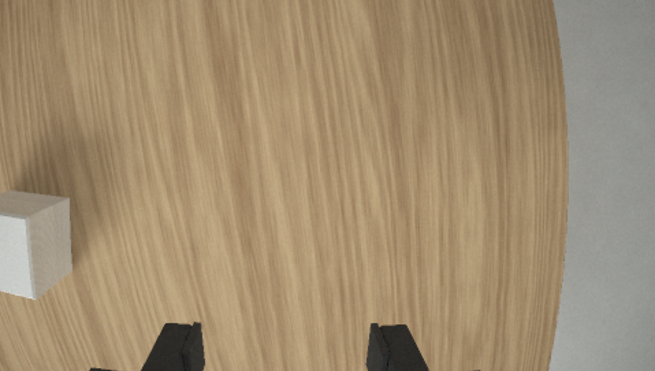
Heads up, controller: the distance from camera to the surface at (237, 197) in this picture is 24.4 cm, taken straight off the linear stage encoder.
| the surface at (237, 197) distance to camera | 24.4 cm |
